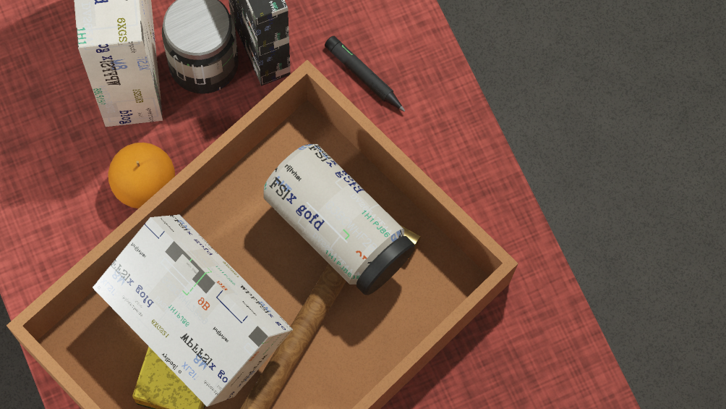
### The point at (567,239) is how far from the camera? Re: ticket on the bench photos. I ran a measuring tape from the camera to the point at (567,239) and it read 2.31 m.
2.31 m

